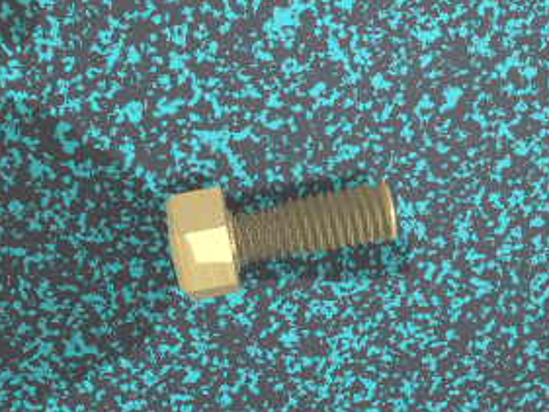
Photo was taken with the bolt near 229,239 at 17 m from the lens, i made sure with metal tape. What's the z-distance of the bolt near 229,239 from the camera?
17 m can't be right. It looks like about 17 cm.
